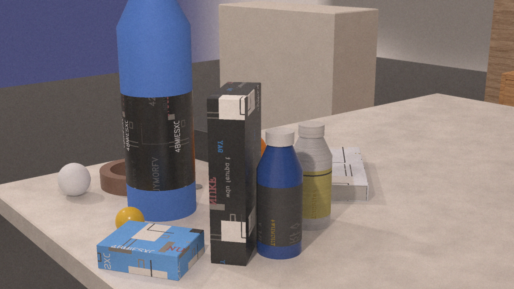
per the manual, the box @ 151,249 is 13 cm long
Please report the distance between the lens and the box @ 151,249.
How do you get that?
Physical size = 13.0 cm (as stated)
Endpoints: (98, 243), (200, 256)
Apparent size = √((200 − 98)² + (256 − 243)²) = 103 px
Focal length ≈ 680 px
Distance = focal length × physical size / apparent size = 680 × 13.0 / 103 = 85.8 cm
